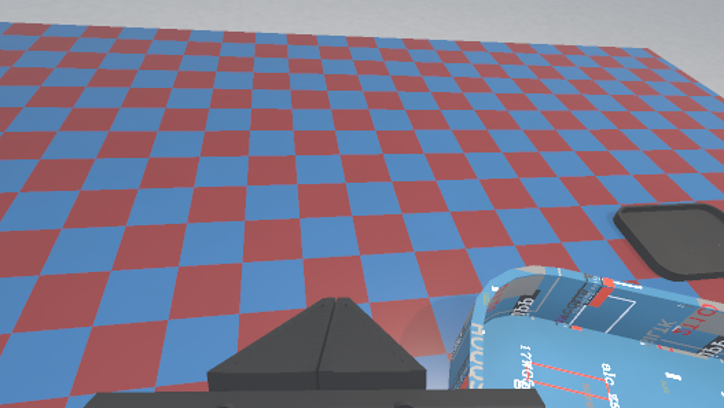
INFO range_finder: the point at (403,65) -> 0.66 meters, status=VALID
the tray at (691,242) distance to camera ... 0.41 meters.
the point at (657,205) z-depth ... 0.44 meters.
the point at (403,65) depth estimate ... 0.66 meters.
